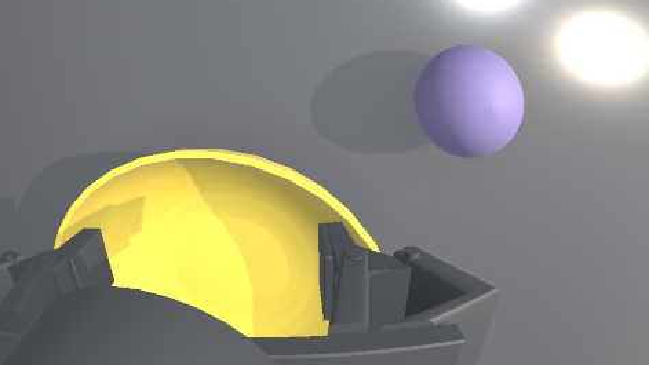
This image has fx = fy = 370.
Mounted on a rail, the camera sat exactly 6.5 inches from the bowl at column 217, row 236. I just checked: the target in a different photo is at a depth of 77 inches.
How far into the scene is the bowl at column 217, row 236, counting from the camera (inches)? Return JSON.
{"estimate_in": 6.5}
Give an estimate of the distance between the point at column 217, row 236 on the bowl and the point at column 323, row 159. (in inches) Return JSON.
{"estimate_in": 2.4}
